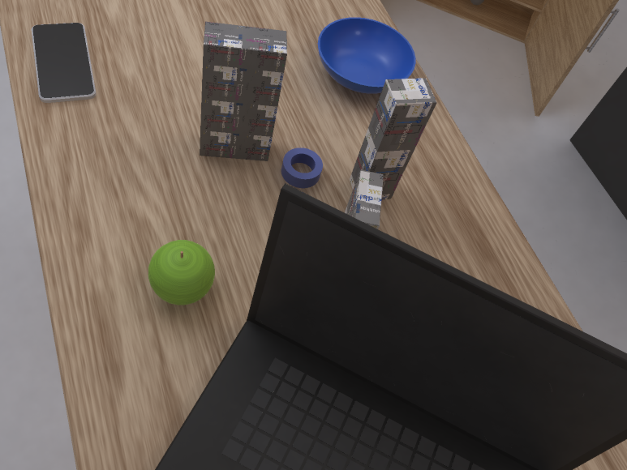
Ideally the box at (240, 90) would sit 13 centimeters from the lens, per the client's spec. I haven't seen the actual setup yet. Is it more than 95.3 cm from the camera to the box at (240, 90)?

No

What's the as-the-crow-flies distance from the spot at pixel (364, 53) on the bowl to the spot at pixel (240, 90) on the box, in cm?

The distance is about 31.8 cm.

